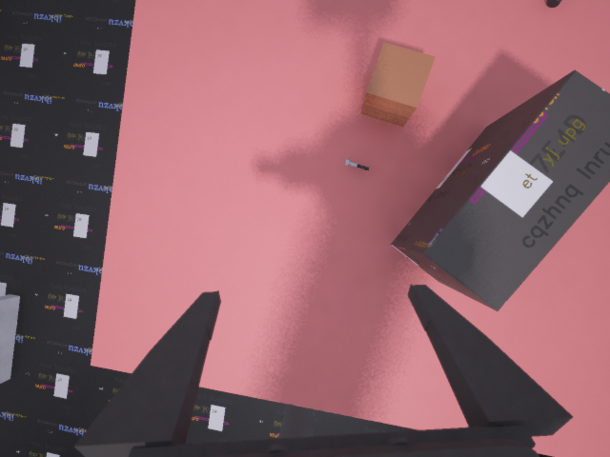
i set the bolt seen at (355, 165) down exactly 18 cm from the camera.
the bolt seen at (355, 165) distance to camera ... 18 cm
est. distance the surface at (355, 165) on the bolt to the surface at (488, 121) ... 9 cm
